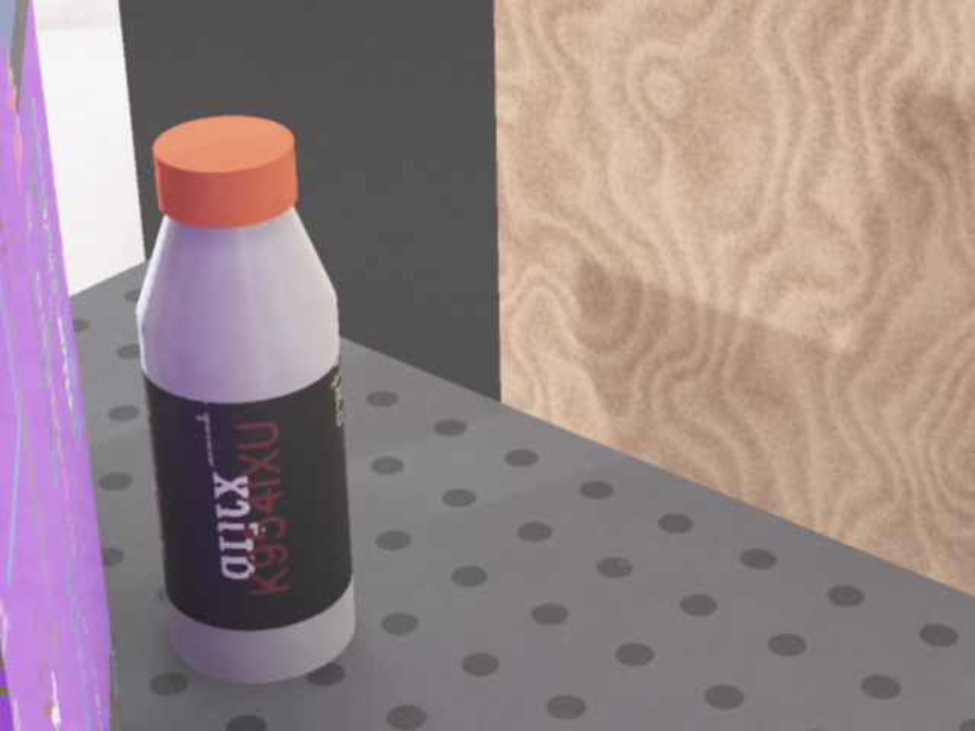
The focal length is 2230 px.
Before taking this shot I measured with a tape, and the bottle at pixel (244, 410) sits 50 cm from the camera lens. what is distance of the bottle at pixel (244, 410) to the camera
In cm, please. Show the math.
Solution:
Depth = 50.0 cm (as stated)
No estimate is needed, so the answer is 50.0 cm.
